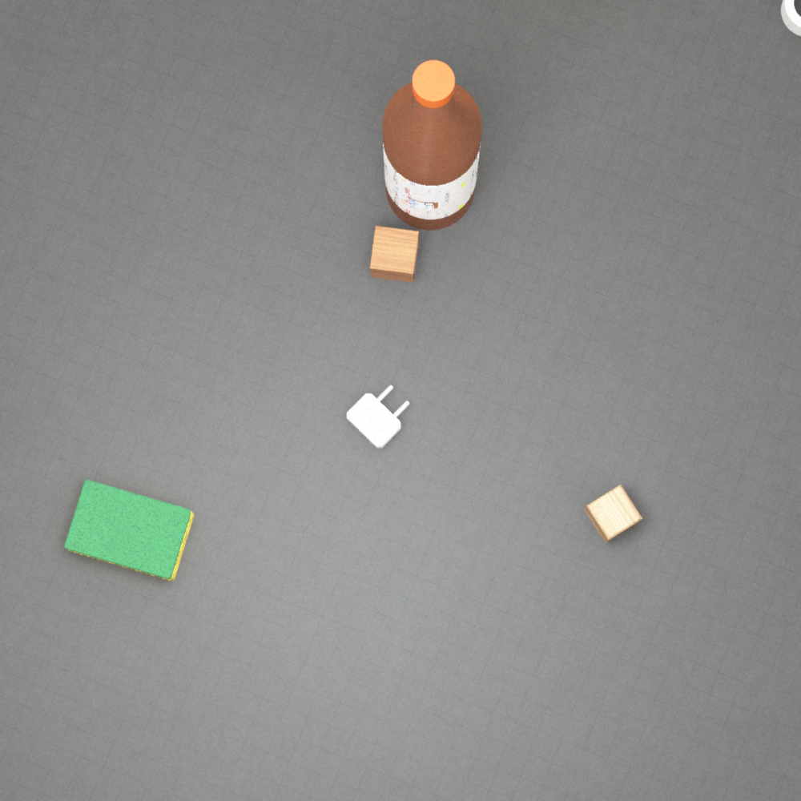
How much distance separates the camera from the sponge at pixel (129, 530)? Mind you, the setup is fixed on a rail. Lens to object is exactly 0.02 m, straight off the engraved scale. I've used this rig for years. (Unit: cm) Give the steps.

0.02 m can't be right, so I'll go by the picture.
Real size ≈ 9.2 cm
Edges: (75, 514), (183, 546)
Apparent size = sqrt((183 - 75)^2 + (546 - 514)^2) = 113 px
Focal length ≈ 2120 px
Distance = focal length * real size / apparent size = 2120 * 9.2 / 113 = 172.6 cm
